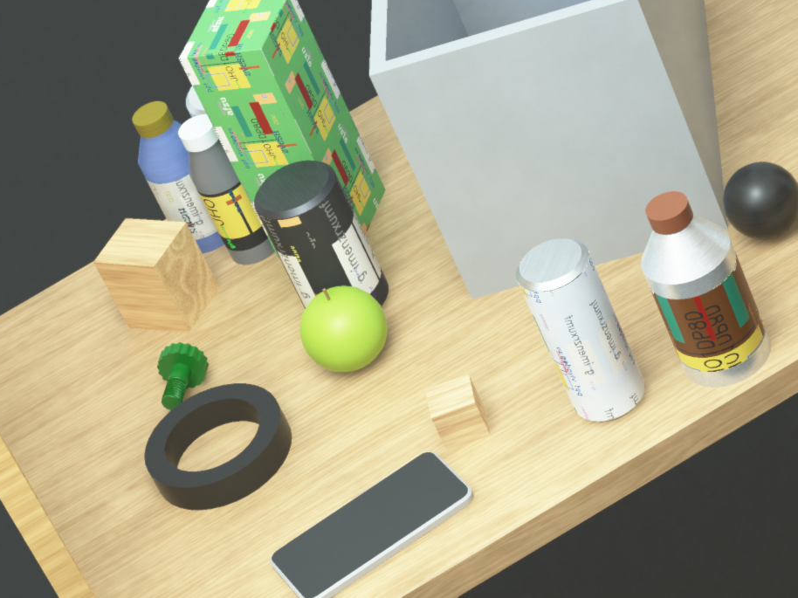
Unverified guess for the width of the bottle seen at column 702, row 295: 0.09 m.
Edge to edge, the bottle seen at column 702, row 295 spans 0.06 m.
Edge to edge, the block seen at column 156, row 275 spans 0.08 m.
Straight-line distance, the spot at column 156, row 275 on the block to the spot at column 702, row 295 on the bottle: 0.49 m.
